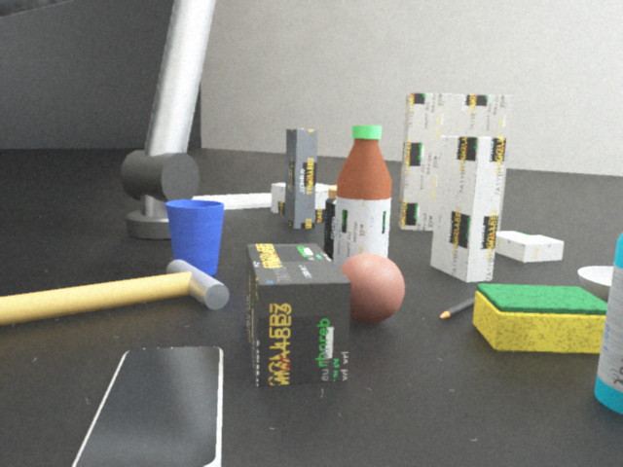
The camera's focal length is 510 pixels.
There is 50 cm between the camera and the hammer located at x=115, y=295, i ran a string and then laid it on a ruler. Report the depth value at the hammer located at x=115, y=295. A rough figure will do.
Based on your figure, 50 cm.
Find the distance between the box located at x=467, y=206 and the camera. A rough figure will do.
63 cm from the camera.
